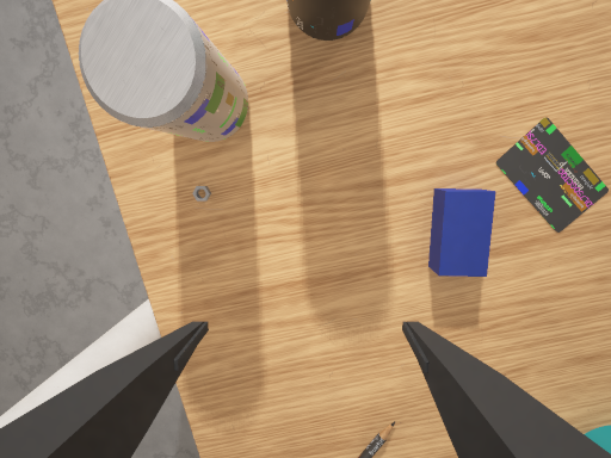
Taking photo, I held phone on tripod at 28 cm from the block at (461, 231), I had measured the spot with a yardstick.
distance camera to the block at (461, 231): 28 cm
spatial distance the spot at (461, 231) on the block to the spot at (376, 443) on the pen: 22 cm
